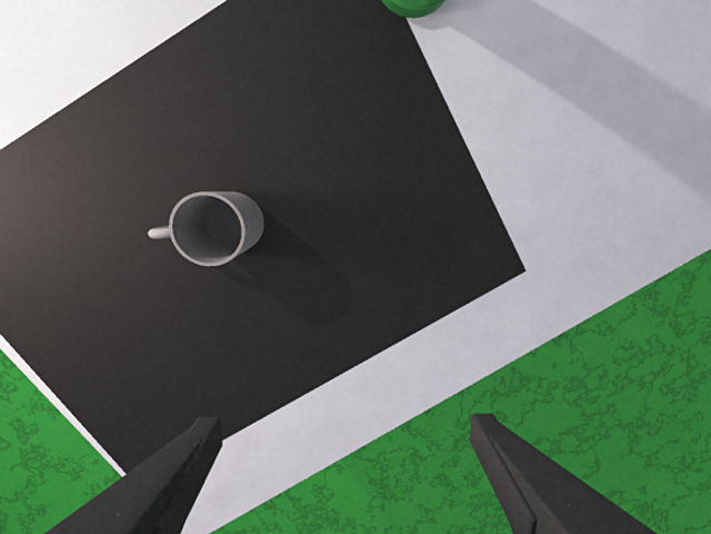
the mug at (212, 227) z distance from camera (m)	0.41
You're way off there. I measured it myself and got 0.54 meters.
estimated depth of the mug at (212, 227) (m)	0.54
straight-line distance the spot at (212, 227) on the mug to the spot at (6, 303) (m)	0.36
